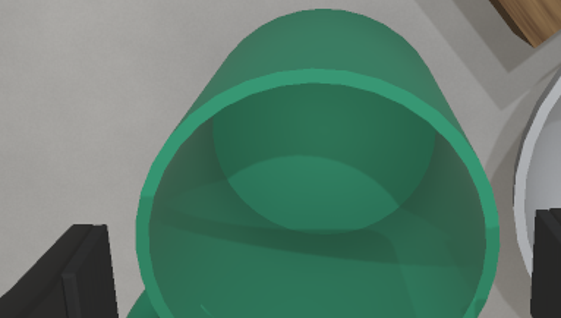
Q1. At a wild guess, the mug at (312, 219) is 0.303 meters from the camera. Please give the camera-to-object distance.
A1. 0.271 meters, roughly.

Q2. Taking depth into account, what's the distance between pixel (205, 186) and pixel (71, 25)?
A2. About 0.072 meters.

